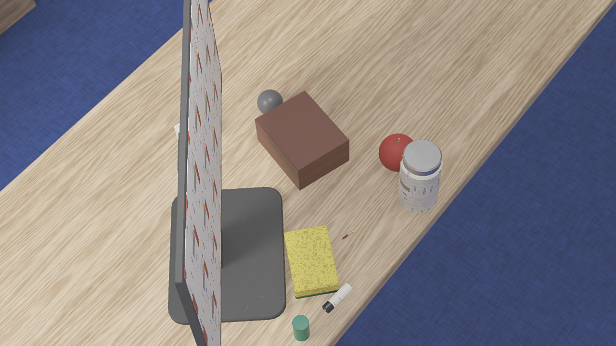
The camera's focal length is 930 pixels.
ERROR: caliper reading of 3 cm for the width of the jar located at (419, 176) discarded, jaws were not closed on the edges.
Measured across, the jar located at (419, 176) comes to 6 cm.
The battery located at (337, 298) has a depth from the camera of 133 cm.
